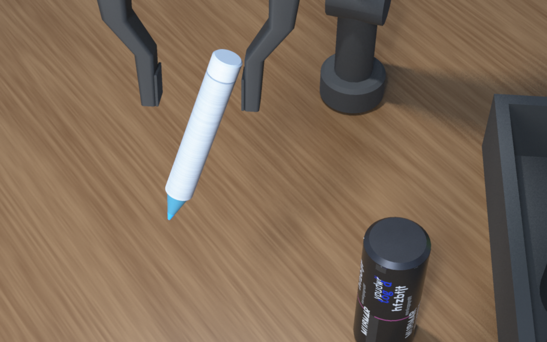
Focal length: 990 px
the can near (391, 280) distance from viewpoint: 77.2 centimetres
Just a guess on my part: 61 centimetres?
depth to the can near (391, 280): 77.2 centimetres
